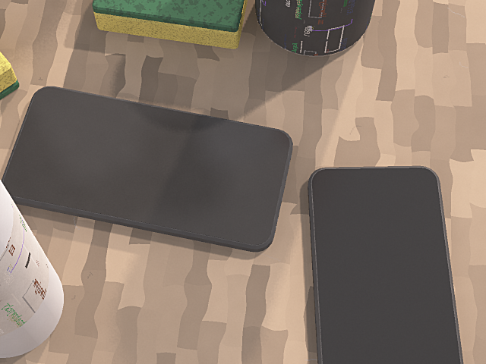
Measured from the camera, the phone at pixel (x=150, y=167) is 49 cm away.
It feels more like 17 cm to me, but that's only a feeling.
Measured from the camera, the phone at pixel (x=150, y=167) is 49 cm away.
